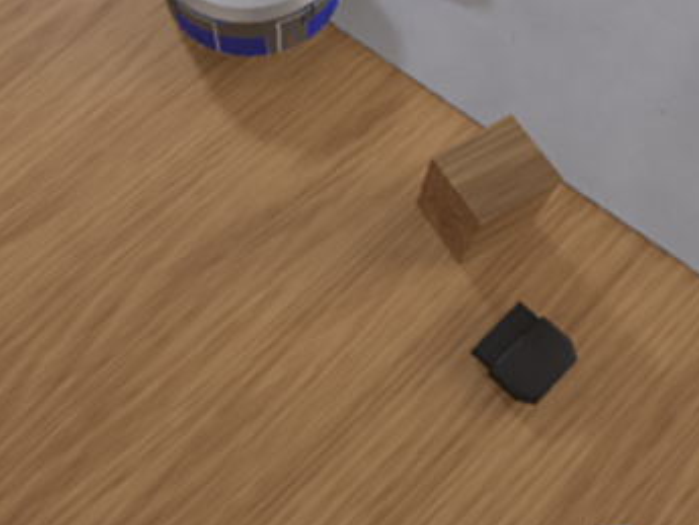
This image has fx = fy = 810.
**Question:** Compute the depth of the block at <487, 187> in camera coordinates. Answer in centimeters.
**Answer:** 30.3 cm

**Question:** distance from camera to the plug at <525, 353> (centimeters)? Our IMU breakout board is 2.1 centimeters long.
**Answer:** 31.9 cm

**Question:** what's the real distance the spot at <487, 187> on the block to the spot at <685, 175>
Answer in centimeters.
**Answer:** 10.5 cm

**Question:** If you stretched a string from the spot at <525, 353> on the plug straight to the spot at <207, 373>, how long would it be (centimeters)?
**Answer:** 12.2 cm

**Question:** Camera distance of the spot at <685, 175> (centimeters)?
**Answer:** 35.7 cm

